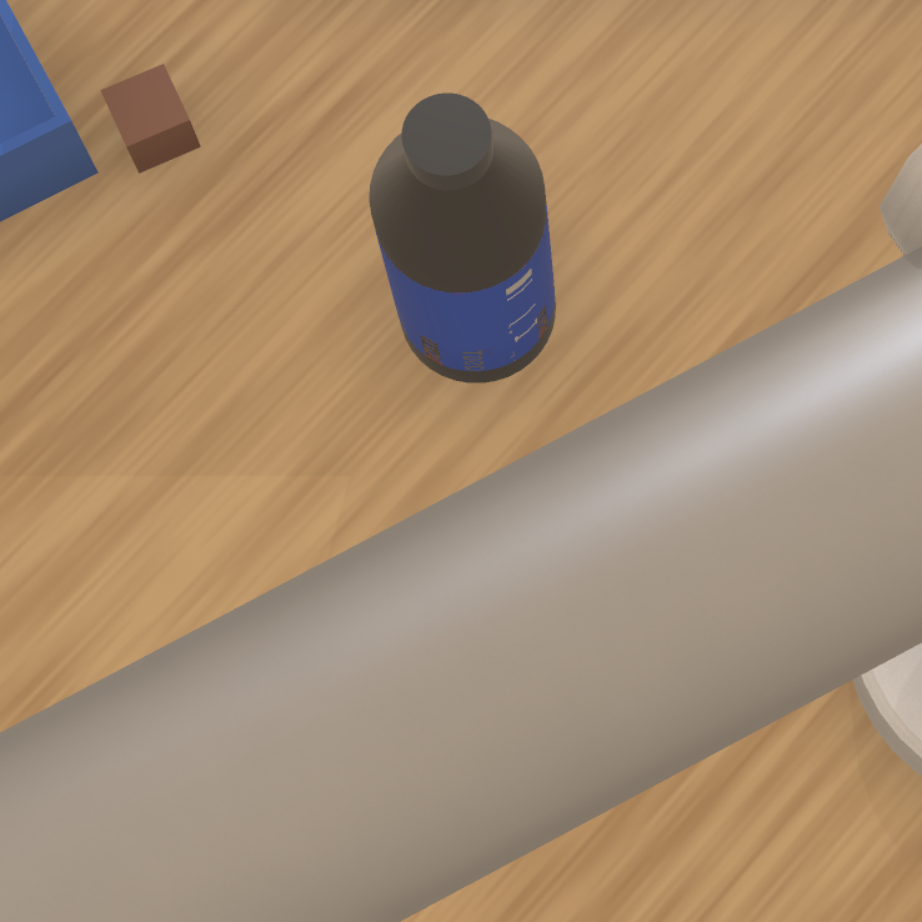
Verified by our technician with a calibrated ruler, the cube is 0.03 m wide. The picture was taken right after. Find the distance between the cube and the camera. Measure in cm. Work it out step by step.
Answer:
Physical size = 3.0 cm (given)
Edges: (120, 132), (182, 104)
Apparent size = sqrt((182 - 120)^2 + (132 - 104)^2) = 68 px
Focal length ≈ 2590 px
Depth = focal length * physical size / apparent size = 2590 * 3.0 / 68 = 114.3 cm
